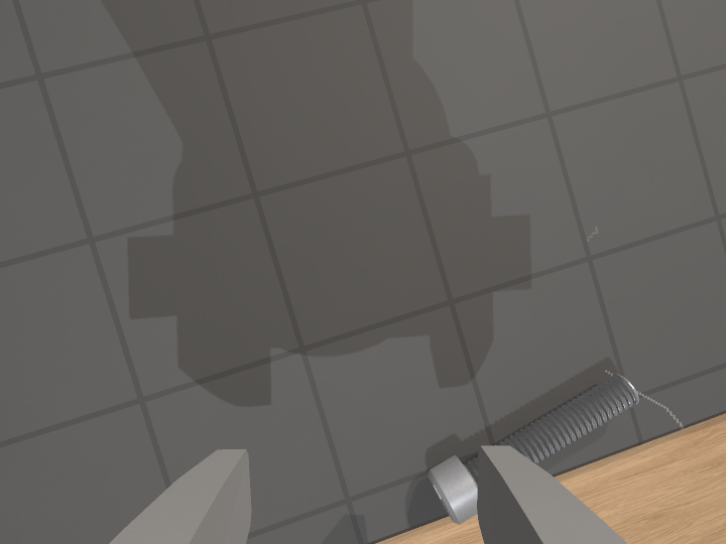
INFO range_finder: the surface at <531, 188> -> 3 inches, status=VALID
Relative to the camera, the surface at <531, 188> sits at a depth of 3 inches.
